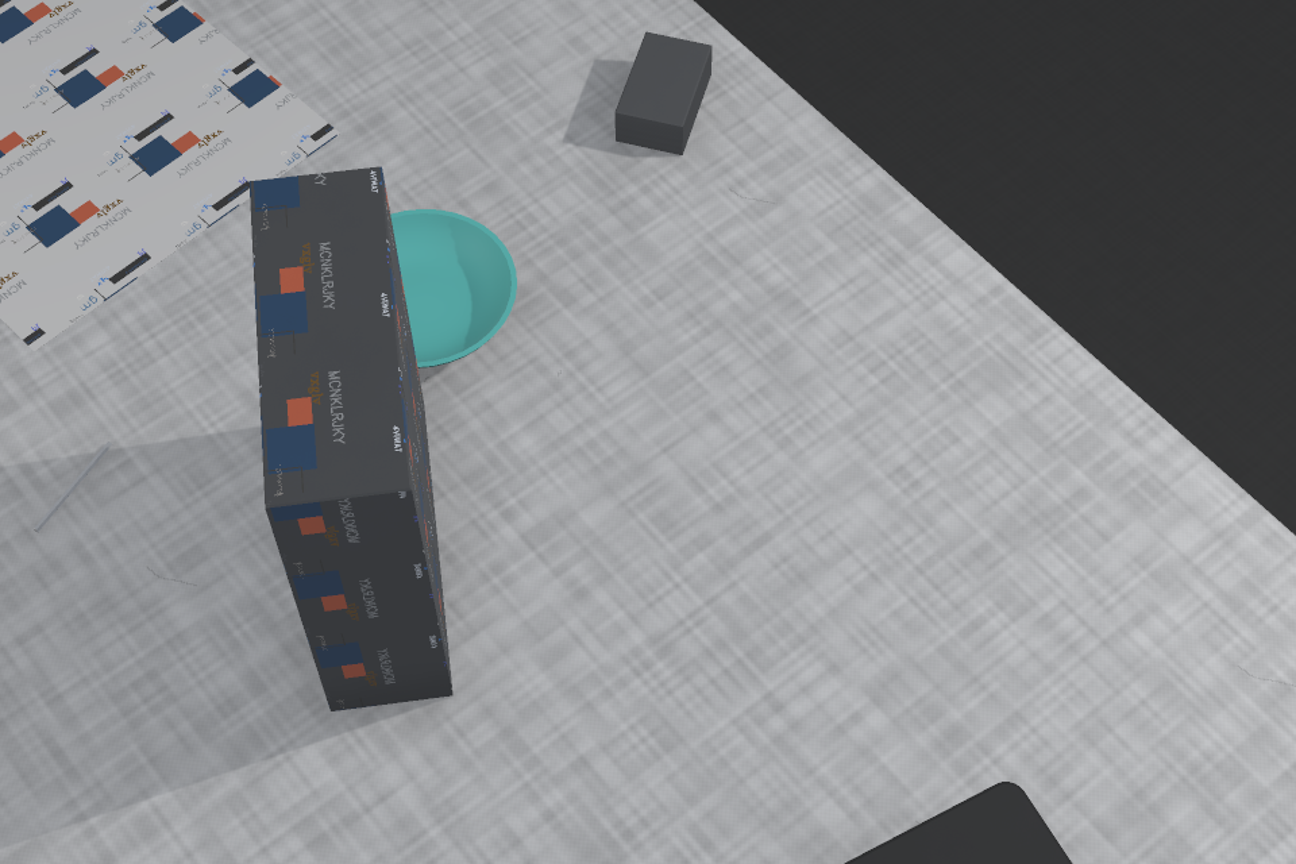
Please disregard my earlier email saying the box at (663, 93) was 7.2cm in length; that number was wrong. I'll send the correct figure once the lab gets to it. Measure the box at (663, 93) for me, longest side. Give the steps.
Distance from the camera ~ 115.2 cm
Endpoints: (644, 146), (682, 39)
Size in the image = sqrt((682 - 644)**2 + (146 - 39)**2) = 114 px
Focal length ~ 2060 px
Physical size = distance from the camera * size in the image / focal length = 115.2 * 114 / 2060 = 6.4 cm
